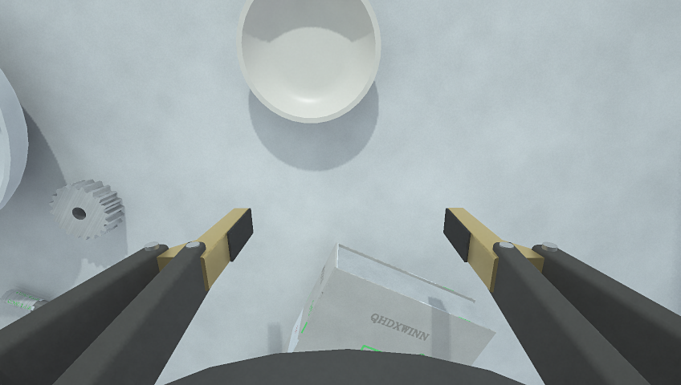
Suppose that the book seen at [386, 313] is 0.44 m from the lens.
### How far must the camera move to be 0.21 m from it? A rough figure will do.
It works out to 0.23 m.

